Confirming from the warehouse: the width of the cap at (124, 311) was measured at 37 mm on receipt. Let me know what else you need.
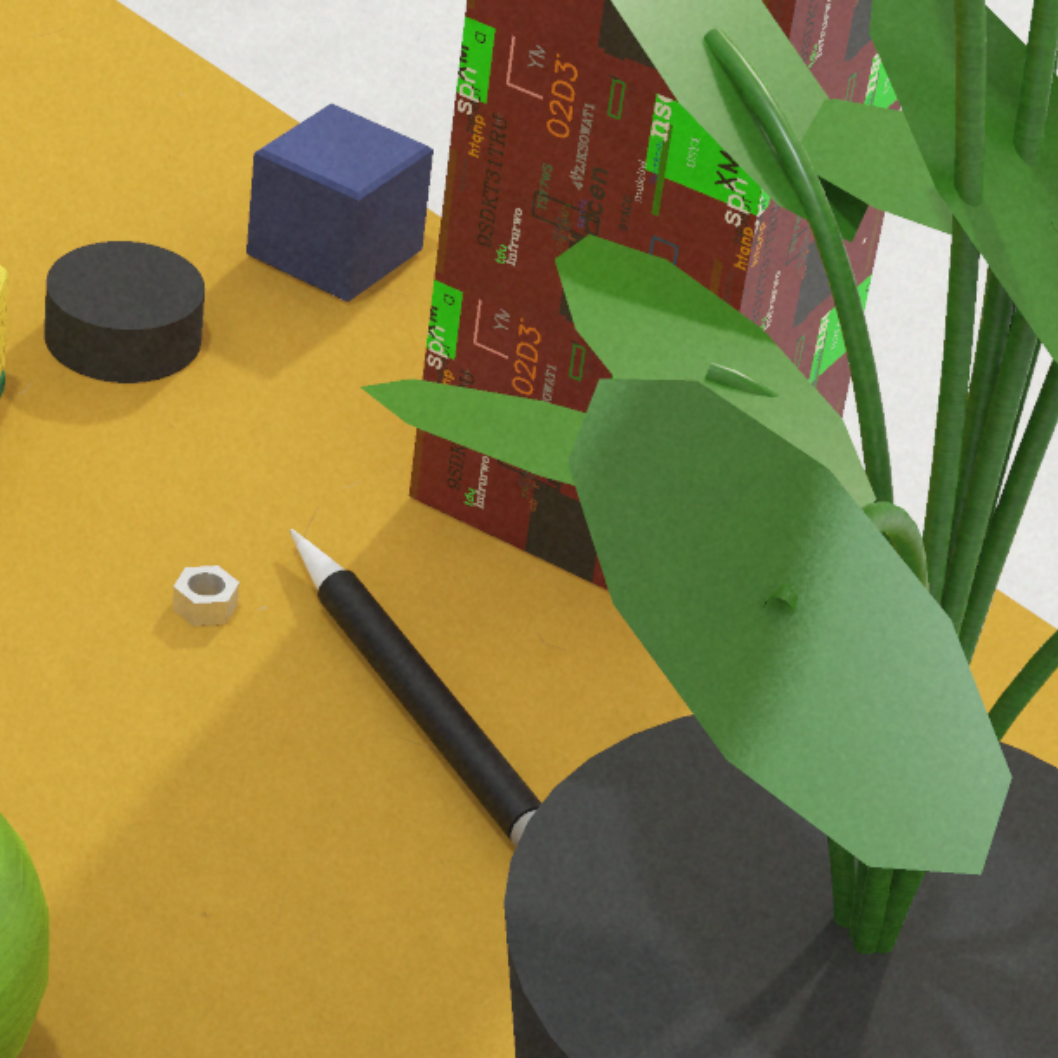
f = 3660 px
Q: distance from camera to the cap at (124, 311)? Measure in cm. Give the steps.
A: True span = 3.7 cm (given)
Endpoints: (46, 309), (202, 314)
Span in the image = √((202 − 46)² + (314 − 309)²) = 156 px
Distance from the camera = focal length × true span / span in the image = 3660 × 3.7 / 156 = 86.8 cm
